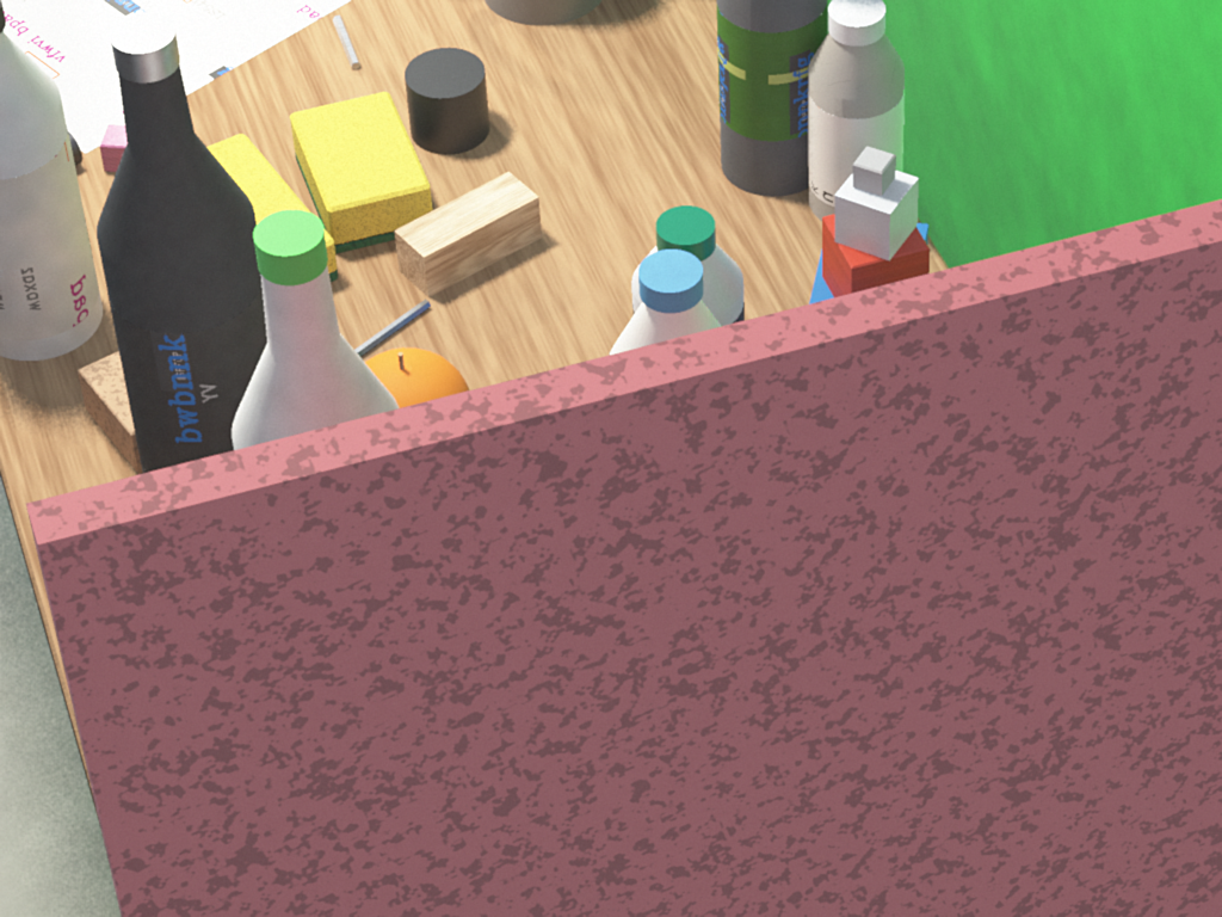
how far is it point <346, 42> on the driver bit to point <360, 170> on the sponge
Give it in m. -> 0.15 metres
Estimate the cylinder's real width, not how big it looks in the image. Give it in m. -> 0.05 metres
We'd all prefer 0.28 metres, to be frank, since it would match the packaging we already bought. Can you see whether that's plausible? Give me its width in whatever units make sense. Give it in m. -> 0.05 metres
